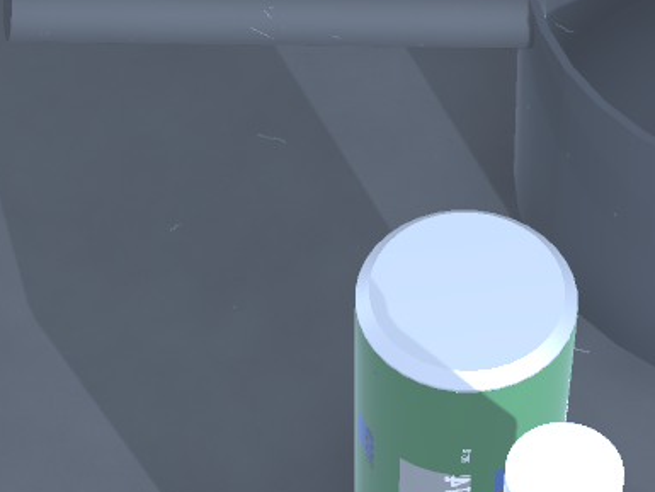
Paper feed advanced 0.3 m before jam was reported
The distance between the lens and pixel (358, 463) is 0.91 m.
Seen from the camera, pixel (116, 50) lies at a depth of 1.07 m.
